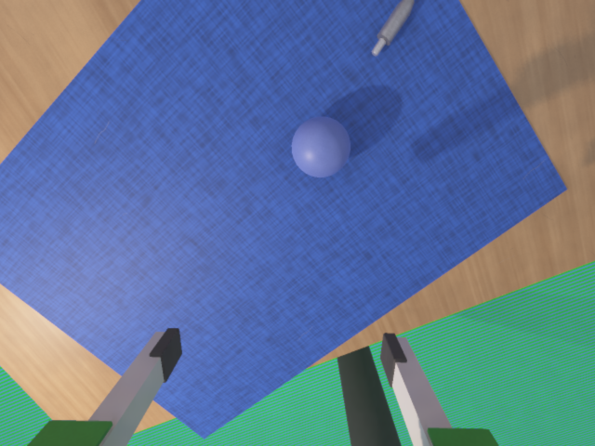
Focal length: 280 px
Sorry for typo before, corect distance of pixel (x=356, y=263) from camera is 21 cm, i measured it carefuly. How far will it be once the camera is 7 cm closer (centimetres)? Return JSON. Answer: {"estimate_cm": 14}
